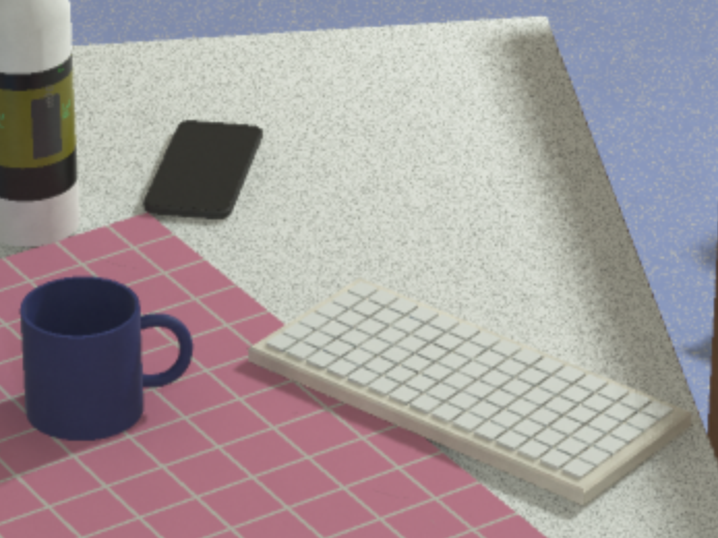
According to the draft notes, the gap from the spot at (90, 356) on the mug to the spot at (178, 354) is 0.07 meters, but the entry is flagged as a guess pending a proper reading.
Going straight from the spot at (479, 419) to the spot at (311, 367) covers 0.14 meters.
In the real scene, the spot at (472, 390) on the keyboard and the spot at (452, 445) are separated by 0.06 meters, point to point.
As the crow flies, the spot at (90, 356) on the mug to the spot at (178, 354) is 0.08 meters.
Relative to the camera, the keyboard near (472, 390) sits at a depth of 2.74 meters.
